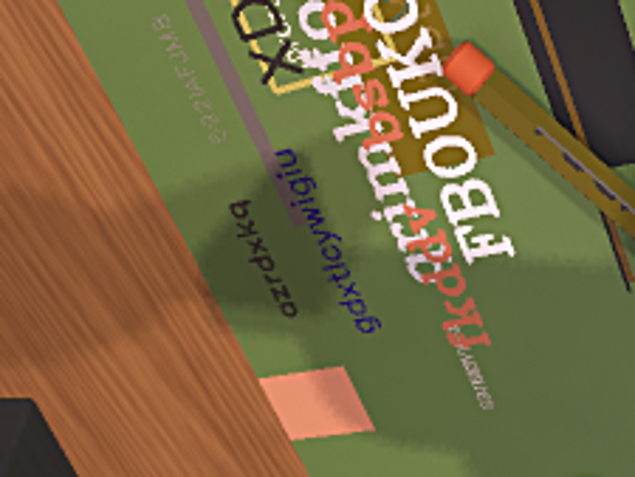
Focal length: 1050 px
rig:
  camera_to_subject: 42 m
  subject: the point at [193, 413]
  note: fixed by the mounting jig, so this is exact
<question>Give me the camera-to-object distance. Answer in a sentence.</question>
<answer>It looks closer to 0.307 m, so I'd double-check that 42 m.</answer>
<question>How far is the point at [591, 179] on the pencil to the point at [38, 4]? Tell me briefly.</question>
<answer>Somewhere around 0.135 m.</answer>
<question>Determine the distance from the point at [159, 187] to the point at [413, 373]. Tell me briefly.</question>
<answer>roughly 0.078 m</answer>
